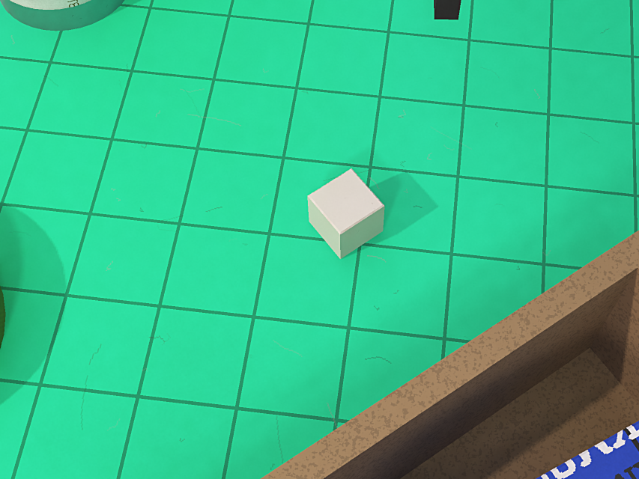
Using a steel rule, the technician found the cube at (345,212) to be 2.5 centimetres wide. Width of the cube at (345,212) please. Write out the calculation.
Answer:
Real size ≈ 2.5 cm (as stated)
Answer: 2.5 cm
